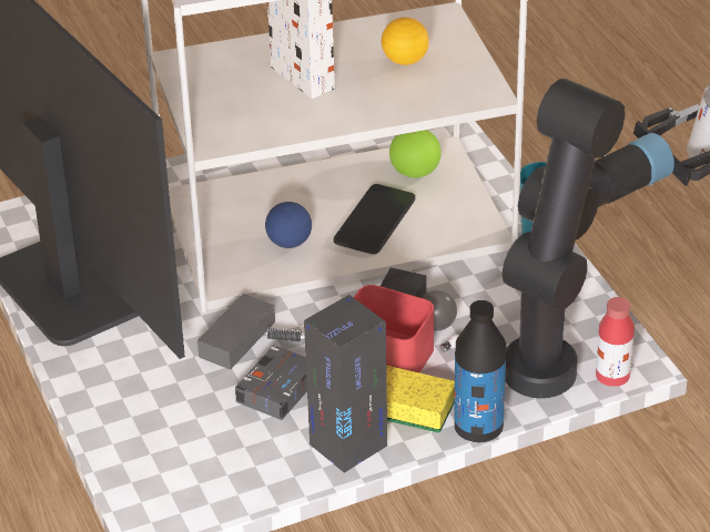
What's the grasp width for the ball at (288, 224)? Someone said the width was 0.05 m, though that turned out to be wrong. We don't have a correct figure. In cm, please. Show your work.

Distance from the camera ≈ 292.9 cm
Endpoints: (265, 224), (311, 224)
Span in pixels = 311 - 265 = 46 px
Focal length ≈ 2070 px
True span = distance from the camera · span in pixels / focal length = 292.9 · 46 / 2070 = 6.5 cm
